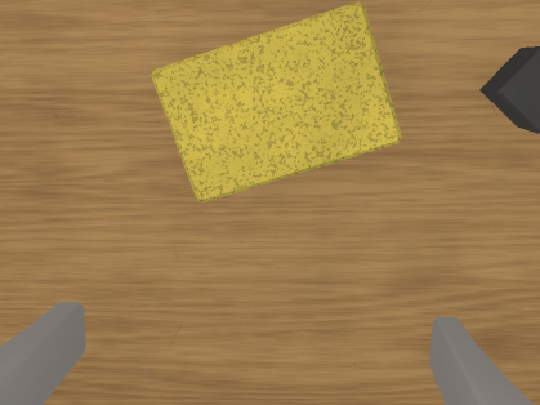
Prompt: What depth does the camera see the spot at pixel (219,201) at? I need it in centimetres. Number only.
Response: 30.5

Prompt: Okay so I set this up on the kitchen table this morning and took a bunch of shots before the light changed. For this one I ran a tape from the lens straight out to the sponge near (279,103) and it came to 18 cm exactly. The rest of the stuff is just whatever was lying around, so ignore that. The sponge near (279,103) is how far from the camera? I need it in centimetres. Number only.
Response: 18

